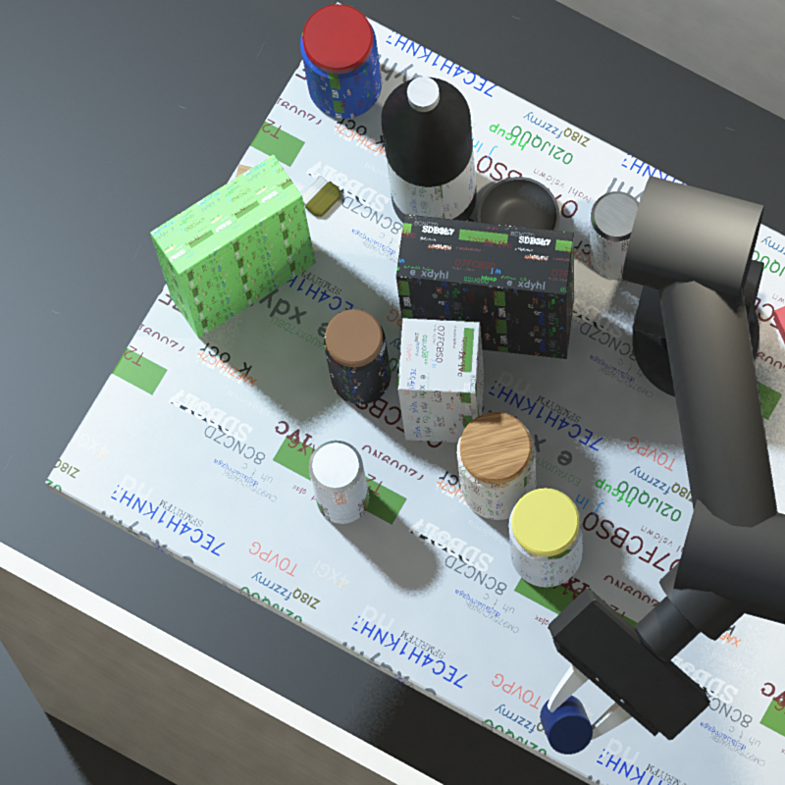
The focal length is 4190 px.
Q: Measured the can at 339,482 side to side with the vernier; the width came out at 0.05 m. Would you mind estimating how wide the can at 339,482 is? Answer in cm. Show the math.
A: True size ≈ 5.0 cm, as given
No estimate is needed, so the answer is 5.0 cm.
